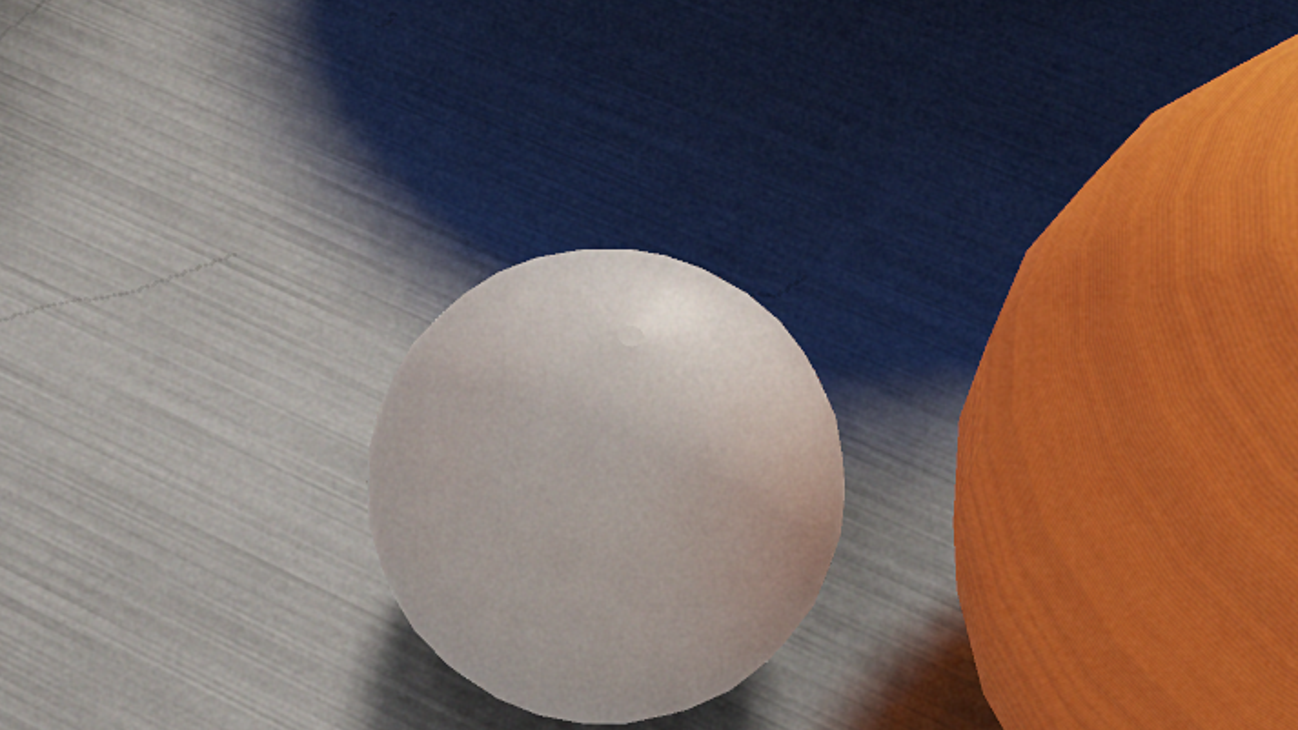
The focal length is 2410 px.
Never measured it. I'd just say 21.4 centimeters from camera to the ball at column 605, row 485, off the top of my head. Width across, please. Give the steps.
Depth ≈ 19.5 cm
Opposite edges: (368, 486), (843, 486)
Size in pixels = 843 − 368 = 475 px
Actual size = depth × size in pixels / focal length = 19.5 × 475 / 2410 = 3.8 cm
